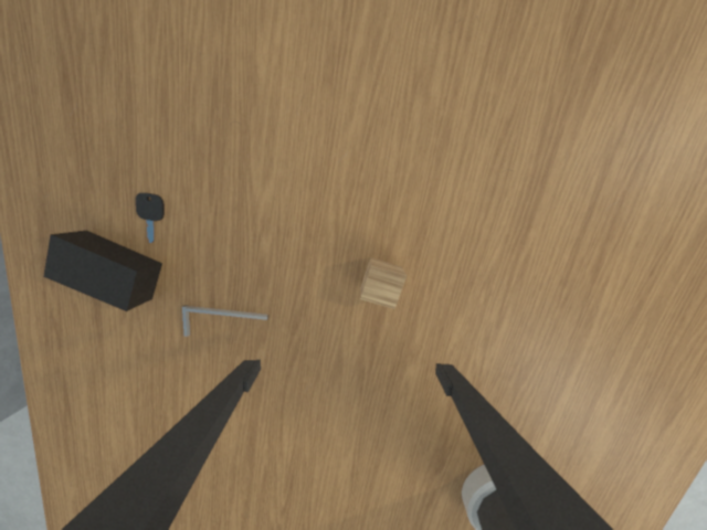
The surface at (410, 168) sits 216 mm from the camera.
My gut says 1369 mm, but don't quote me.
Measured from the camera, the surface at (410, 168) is 216 mm away.
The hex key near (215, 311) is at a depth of 249 mm.
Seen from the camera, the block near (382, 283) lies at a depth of 210 mm.
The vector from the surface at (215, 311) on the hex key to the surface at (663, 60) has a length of 400 mm.
